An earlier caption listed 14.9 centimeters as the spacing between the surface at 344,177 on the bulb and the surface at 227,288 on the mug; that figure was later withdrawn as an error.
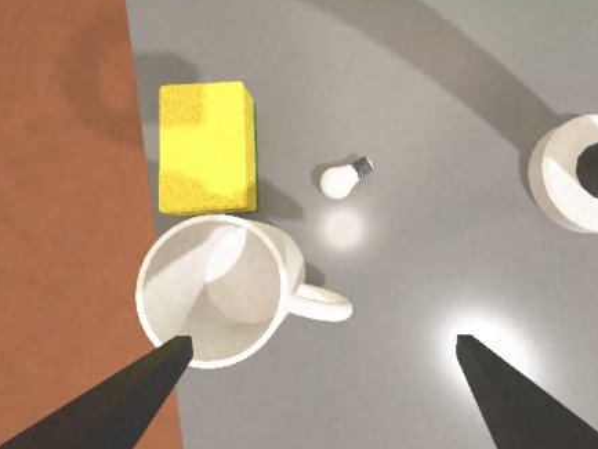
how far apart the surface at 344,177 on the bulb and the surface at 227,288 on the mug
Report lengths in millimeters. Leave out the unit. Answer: 120
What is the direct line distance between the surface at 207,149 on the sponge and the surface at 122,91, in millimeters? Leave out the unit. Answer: 1018
